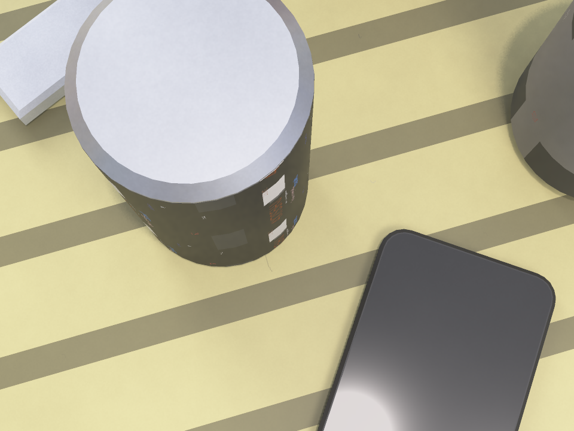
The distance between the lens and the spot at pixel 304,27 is 14 in.
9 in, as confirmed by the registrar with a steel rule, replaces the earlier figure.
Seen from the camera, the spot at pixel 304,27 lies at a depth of 9 in.
